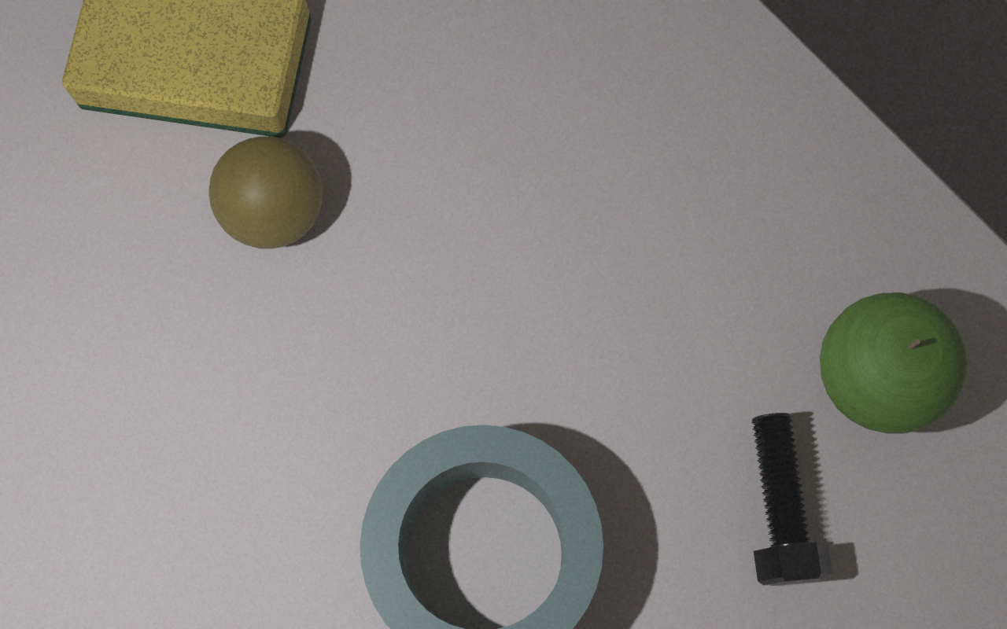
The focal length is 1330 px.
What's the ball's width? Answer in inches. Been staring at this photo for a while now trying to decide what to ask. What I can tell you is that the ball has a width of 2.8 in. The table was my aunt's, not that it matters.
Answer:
2.8 in.
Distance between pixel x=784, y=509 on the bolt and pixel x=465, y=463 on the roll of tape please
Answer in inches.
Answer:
7.9 in.
